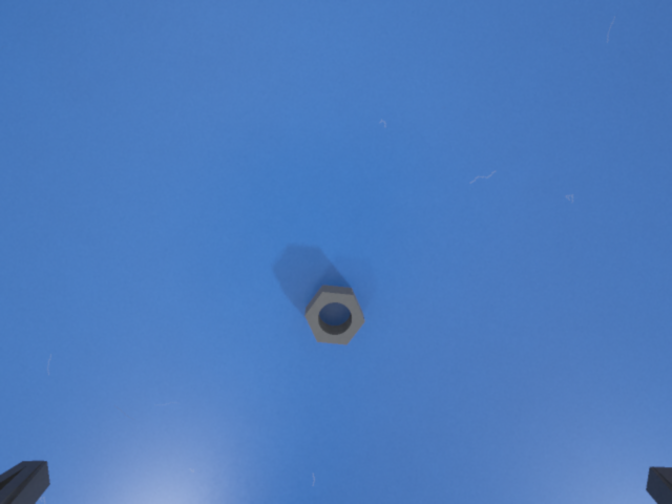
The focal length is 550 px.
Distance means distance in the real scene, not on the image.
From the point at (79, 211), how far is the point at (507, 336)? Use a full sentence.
Taking depth into account, the point at (79, 211) and the point at (507, 336) are 6.6 inches apart.
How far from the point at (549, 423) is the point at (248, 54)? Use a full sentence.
From the point at (248, 54) to the point at (549, 423) it is 7.2 inches.
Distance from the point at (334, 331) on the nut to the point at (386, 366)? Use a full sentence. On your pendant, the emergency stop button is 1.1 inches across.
Going straight from the point at (334, 331) on the nut to the point at (386, 366) covers 1.1 inches.
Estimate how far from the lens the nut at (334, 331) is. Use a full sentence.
The distance from the camera to the nut at (334, 331) is 8.1 inches.
